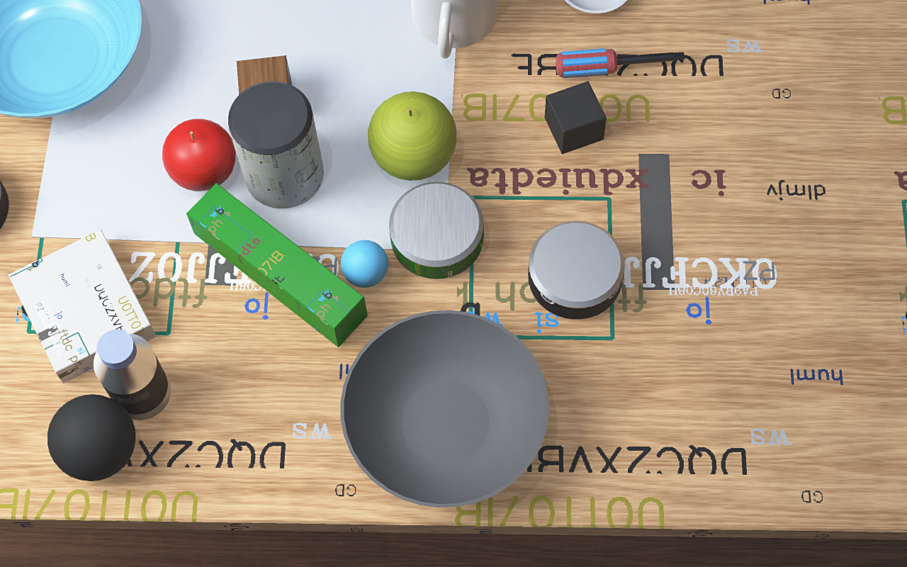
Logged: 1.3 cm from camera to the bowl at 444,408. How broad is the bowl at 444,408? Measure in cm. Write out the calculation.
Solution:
1.3 cm can't be right, so I'll go by the picture.
Depth ~ 131.9 cm
Edges: (340, 408), (548, 408)
Size in the image = 548 - 340 = 208 px
Focal length ~ 1560 px
Physical size = depth * size in the image / focal length = 131.9 * 208 / 1560 = 17.6 cm
